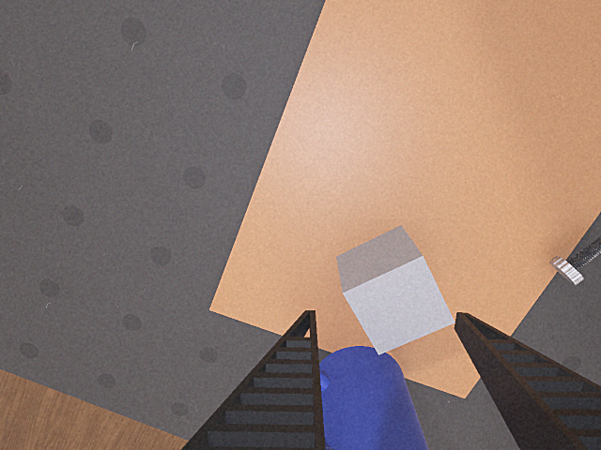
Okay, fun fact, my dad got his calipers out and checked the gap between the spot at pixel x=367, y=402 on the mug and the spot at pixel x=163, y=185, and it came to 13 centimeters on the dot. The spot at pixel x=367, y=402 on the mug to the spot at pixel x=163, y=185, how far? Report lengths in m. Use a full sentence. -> The direct distance between the spot at pixel x=367, y=402 on the mug and the spot at pixel x=163, y=185 works out to 0.13 meters.
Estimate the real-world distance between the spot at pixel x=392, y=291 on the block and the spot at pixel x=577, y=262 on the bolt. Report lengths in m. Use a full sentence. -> The straight-line distance between the spot at pixel x=392, y=291 on the block and the spot at pixel x=577, y=262 on the bolt is 0.091 meters.
